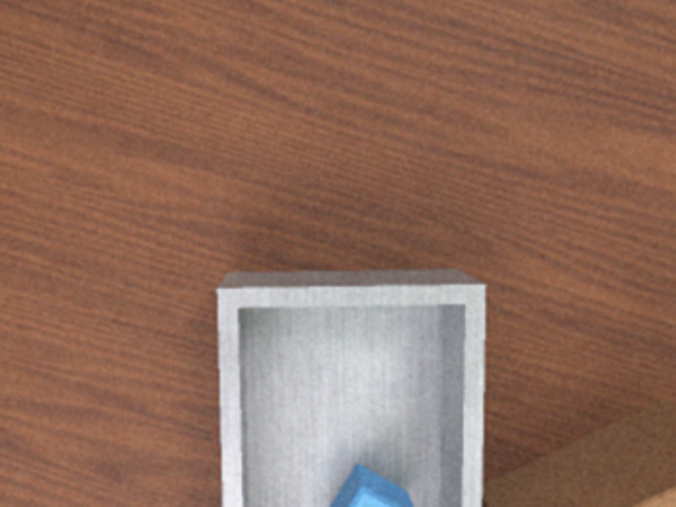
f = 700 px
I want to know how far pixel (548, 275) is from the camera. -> 9.8 inches
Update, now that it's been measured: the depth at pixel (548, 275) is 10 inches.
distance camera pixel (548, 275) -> 10 inches
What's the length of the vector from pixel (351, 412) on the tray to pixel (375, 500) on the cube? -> 1.2 inches
